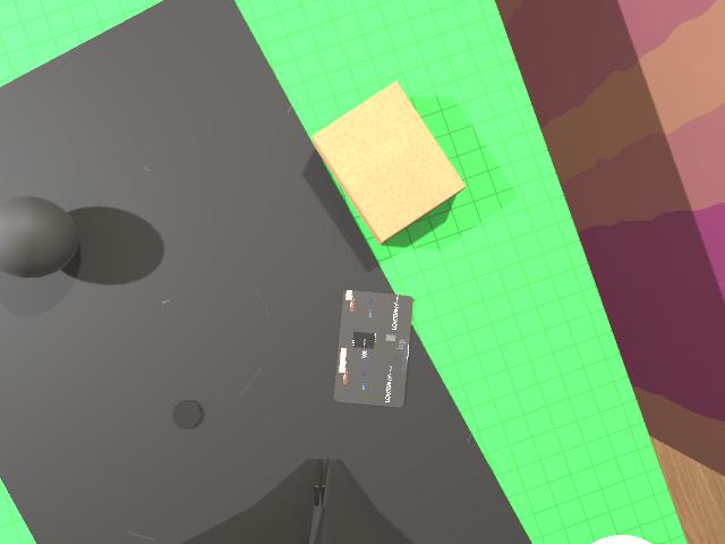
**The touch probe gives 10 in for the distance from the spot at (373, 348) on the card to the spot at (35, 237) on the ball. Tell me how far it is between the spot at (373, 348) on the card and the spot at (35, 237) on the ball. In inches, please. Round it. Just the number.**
10

